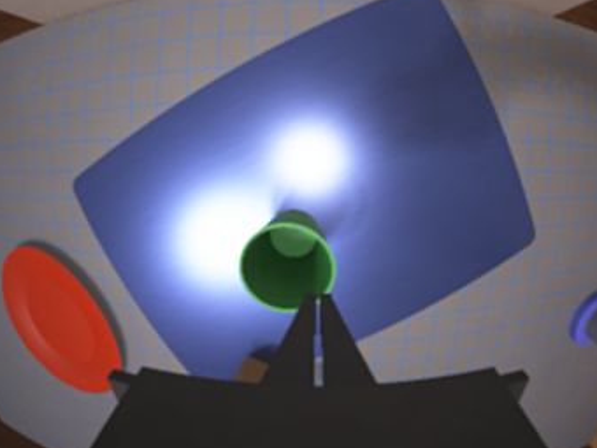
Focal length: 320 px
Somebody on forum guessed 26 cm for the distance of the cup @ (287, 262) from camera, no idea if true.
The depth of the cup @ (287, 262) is 32 cm.
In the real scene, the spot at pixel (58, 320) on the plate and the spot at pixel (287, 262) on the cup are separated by 38 cm, point to point.
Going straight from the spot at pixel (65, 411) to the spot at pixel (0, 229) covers 38 cm.
